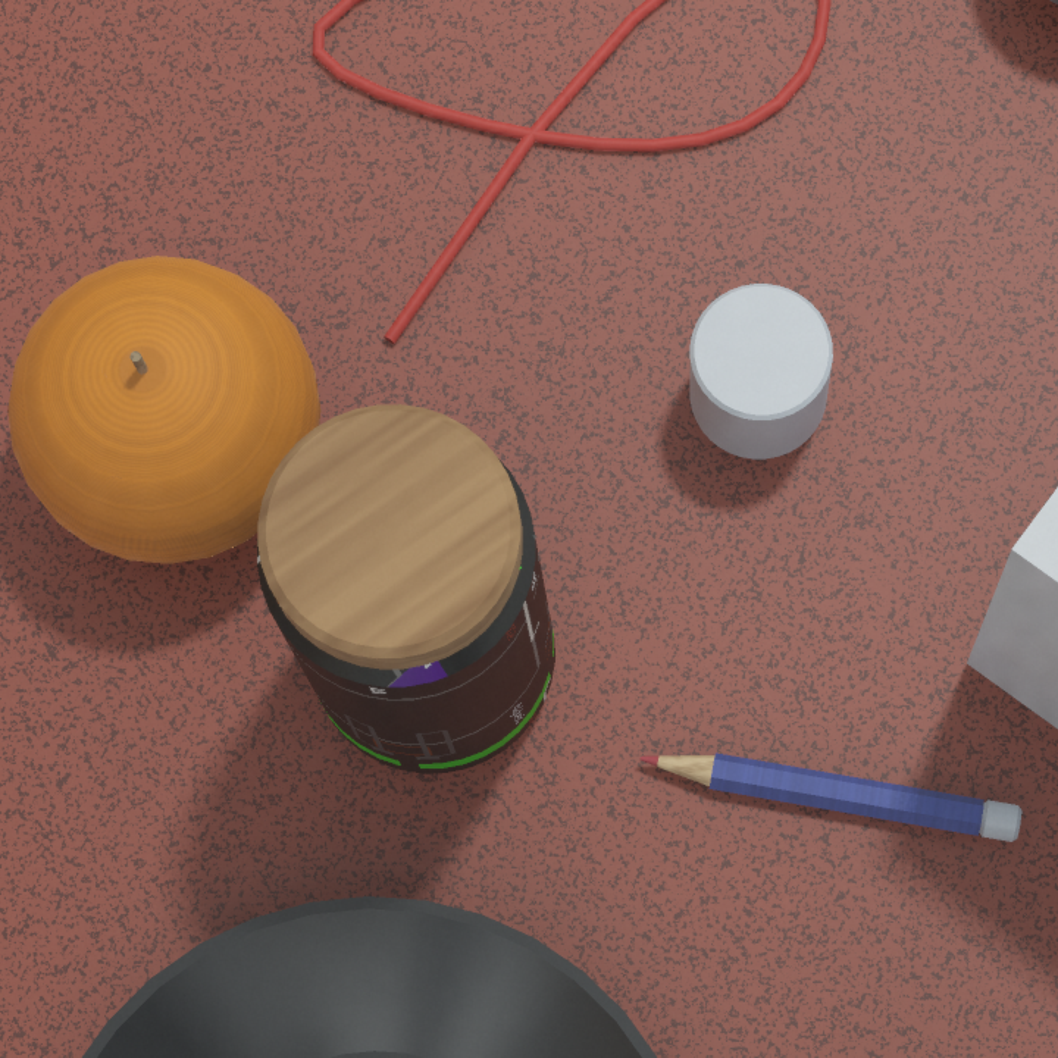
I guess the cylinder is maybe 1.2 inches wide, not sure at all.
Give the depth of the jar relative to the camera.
The distance from the camera to the jar is 27.4 inches.
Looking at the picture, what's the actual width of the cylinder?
For the cylinder, the width is 1.3 inches.
